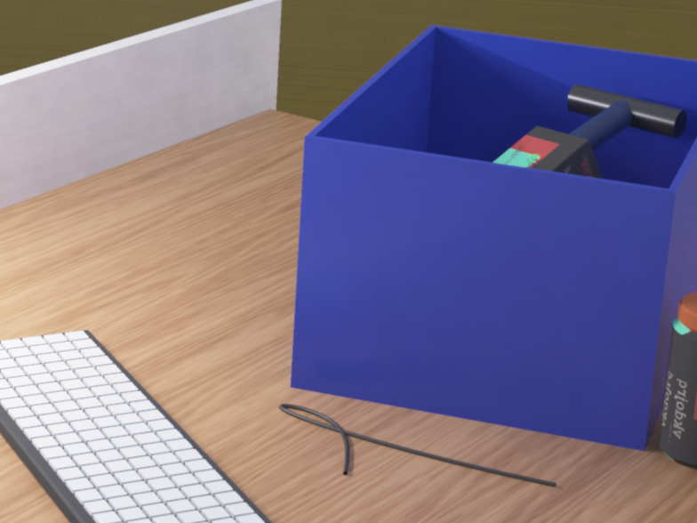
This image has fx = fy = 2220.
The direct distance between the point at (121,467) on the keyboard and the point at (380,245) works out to 1 foot.
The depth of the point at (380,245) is 6 feet.
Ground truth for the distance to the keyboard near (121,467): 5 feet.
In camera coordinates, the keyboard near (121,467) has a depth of 5 feet.
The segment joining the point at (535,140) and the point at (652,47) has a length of 7 feet.
